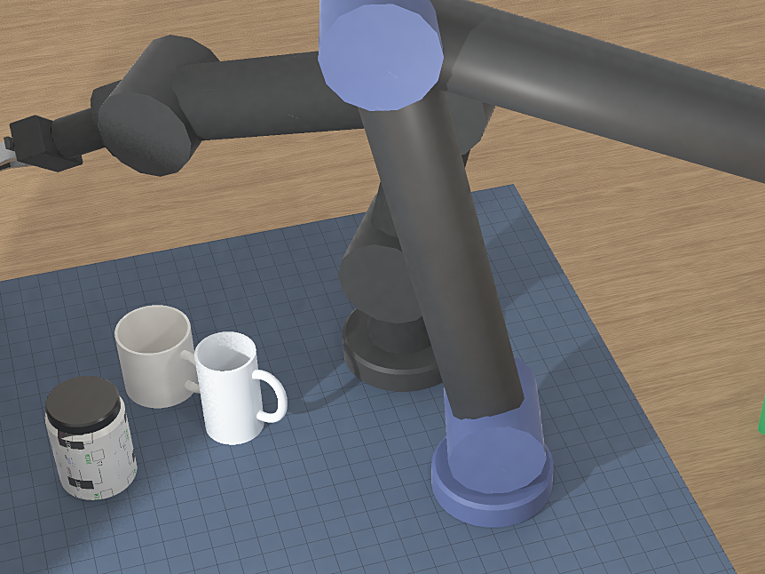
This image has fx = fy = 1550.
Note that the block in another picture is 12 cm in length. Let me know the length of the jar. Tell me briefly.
It measures roughly 13 cm.
